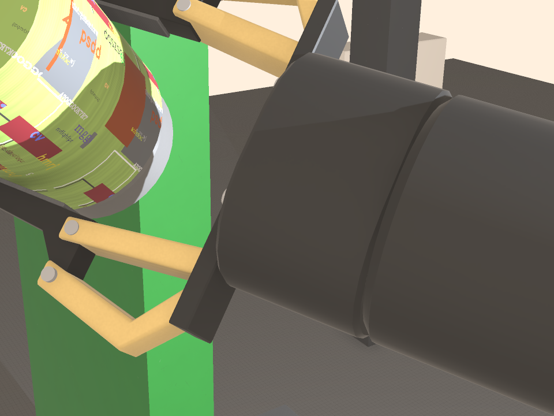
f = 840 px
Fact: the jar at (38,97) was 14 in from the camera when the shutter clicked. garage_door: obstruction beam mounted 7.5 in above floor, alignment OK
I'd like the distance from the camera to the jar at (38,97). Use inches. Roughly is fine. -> 14 in from the camera.
